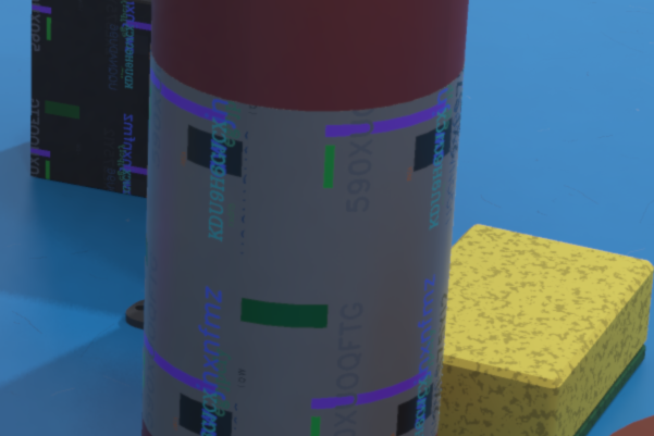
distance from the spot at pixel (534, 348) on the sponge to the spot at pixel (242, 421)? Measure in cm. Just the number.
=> 13.5
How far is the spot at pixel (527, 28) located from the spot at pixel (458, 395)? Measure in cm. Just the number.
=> 39.3
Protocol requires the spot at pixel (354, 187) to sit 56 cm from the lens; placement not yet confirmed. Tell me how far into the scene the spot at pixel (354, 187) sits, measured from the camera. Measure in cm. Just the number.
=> 82.5
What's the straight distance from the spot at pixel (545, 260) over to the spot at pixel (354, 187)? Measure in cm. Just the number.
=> 20.2
